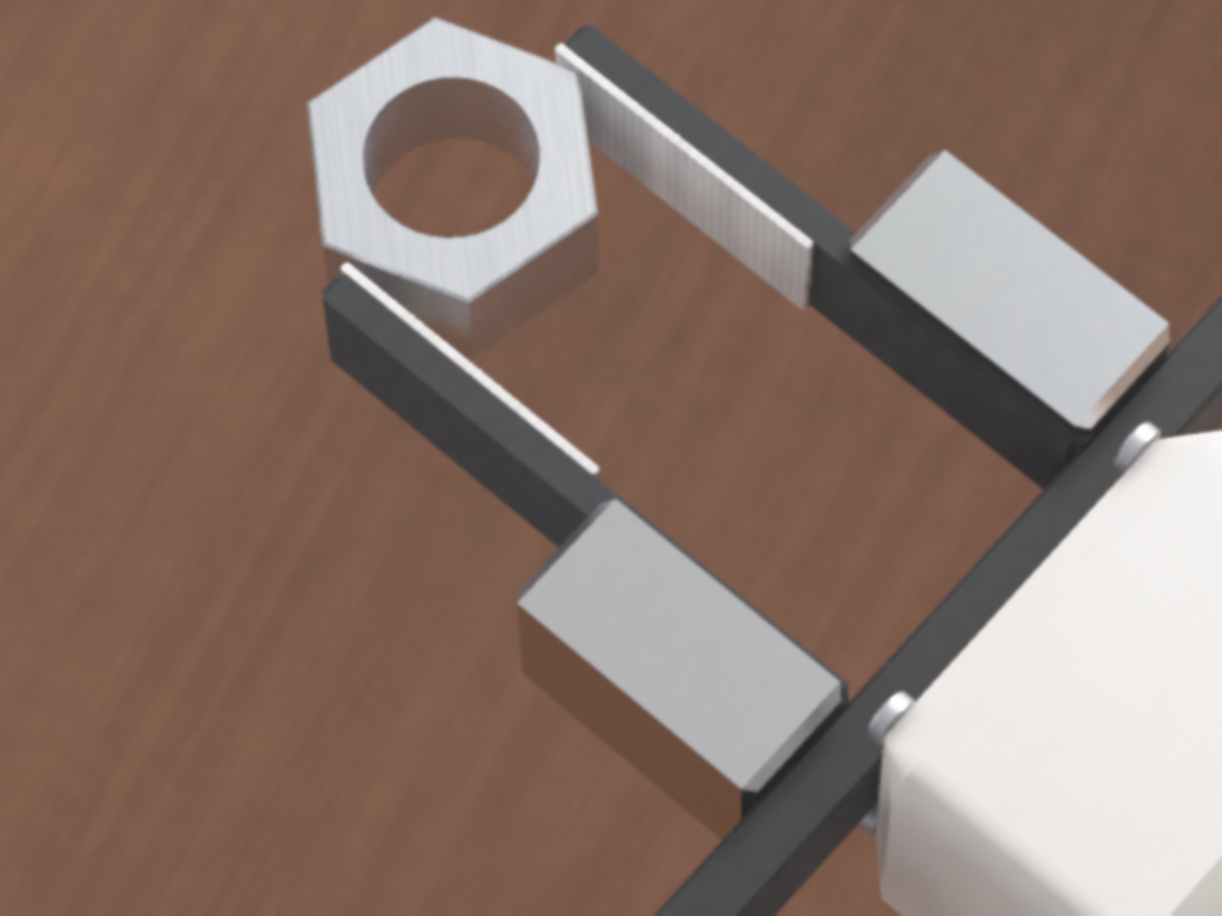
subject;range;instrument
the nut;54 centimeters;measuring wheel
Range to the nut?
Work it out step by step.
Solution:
Distance ~ 54.0 cm, as given
So the depth is 54.0 cm.
